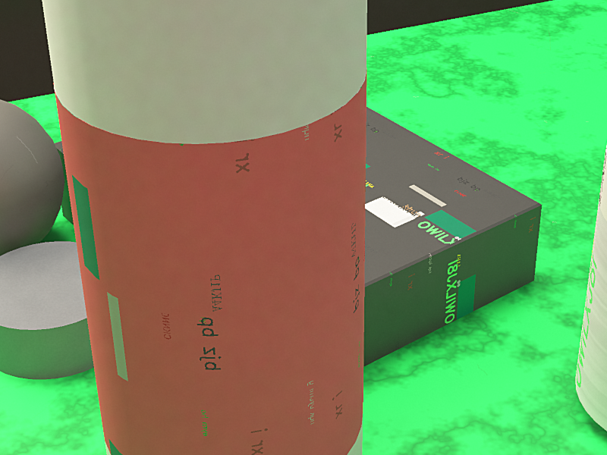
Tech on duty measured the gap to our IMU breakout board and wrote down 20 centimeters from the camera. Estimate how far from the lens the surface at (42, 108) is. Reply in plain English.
I'd estimate 61.4 centimeters.
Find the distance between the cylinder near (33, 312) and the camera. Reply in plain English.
43.1 centimeters, roughly.
